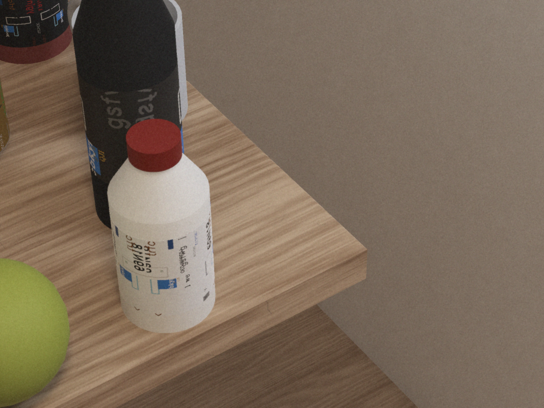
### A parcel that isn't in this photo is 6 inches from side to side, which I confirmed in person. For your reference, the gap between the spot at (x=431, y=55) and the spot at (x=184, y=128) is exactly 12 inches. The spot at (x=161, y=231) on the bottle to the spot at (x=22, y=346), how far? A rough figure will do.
3 inches

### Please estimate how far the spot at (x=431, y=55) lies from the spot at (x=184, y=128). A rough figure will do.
12 inches

